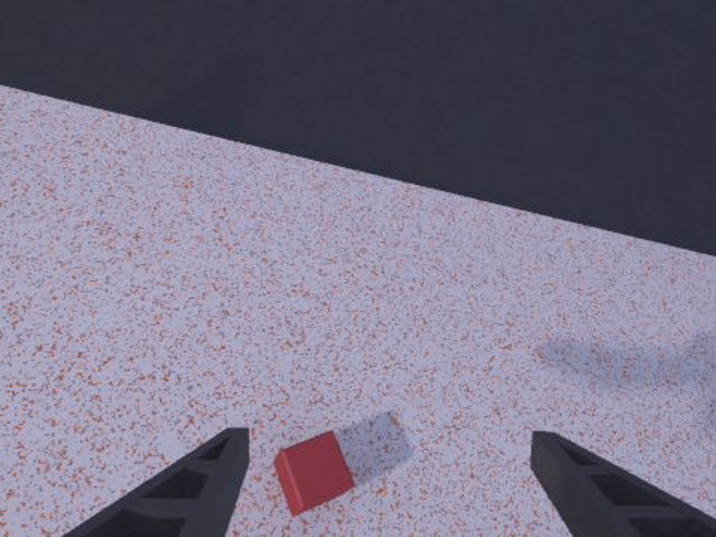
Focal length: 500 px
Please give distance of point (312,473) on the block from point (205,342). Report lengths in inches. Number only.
3.1
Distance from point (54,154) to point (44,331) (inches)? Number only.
4.1
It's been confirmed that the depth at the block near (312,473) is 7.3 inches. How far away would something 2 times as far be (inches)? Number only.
14.6
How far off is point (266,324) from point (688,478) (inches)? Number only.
8.7
